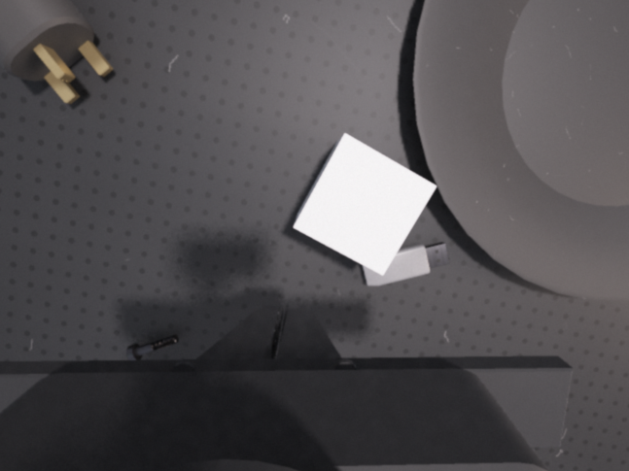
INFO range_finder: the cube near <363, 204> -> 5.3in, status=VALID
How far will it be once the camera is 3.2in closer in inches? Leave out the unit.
2.1
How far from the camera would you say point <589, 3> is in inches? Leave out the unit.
6
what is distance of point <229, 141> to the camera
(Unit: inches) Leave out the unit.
6.6
